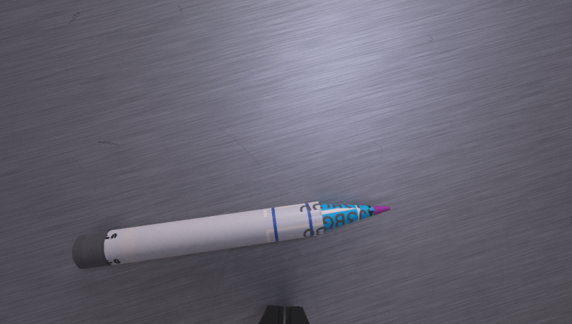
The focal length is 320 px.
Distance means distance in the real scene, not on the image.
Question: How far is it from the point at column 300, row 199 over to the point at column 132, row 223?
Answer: 6.4 centimeters

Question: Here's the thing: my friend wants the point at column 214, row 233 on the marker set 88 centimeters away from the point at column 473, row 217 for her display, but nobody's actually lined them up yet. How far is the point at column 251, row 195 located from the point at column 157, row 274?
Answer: 4.5 centimeters

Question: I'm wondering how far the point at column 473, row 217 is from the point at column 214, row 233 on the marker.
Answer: 9.9 centimeters

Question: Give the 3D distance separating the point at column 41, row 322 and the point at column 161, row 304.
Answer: 4.4 centimeters

